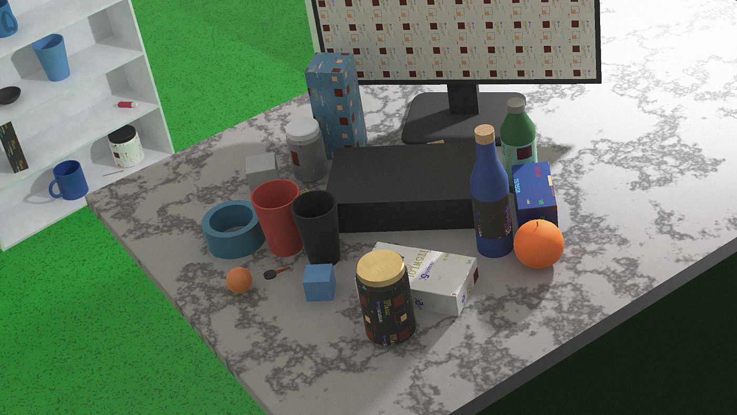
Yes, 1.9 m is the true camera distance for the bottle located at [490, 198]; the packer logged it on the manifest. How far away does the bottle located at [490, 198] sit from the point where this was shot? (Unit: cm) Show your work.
Distance from the camera ≈ 190.0 cm (from the question)
No estimate is needed, so the answer is 190.0 cm.
